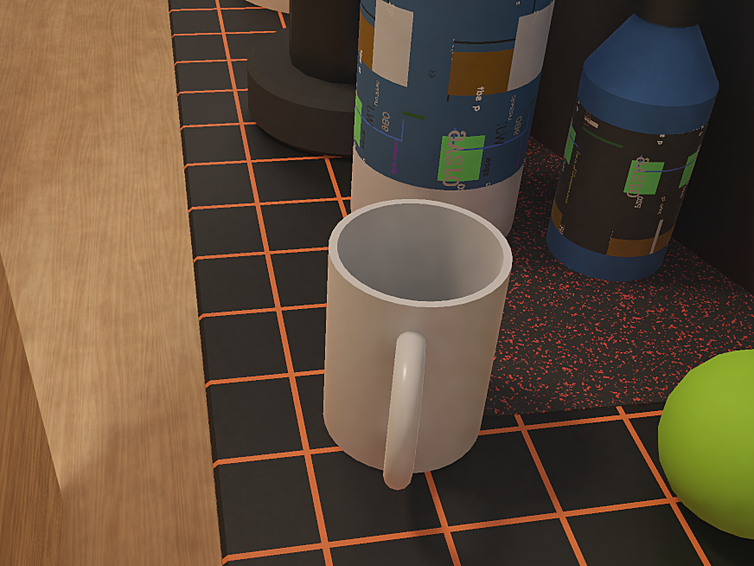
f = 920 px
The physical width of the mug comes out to 2.4 inches.
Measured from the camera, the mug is 12.2 inches away.
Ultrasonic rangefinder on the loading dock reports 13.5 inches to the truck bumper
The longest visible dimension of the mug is 4.1 inches.
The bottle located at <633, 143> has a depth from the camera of 16.1 inches.
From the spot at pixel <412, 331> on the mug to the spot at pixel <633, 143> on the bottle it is 6.6 inches.
